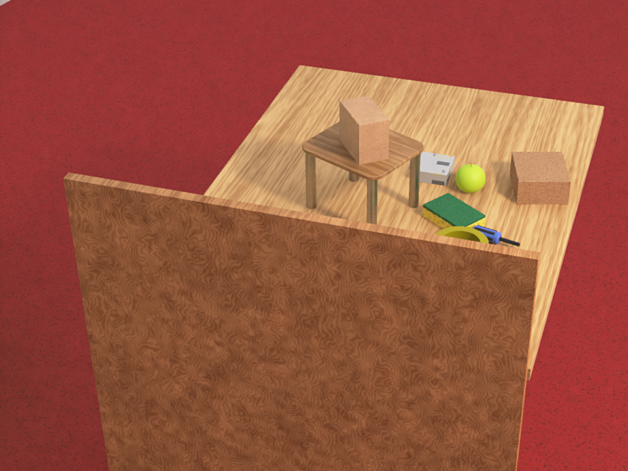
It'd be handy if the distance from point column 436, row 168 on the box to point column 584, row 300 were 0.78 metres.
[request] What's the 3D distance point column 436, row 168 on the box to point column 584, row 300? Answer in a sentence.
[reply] Taking depth into account, point column 436, row 168 on the box and point column 584, row 300 are 1.26 metres apart.
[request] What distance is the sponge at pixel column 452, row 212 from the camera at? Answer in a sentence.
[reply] The depth at the sponge at pixel column 452, row 212 is 2.49 metres.
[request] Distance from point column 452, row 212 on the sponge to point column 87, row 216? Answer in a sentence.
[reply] The straight-line distance between point column 452, row 212 on the sponge and point column 87, row 216 is 0.8 metres.
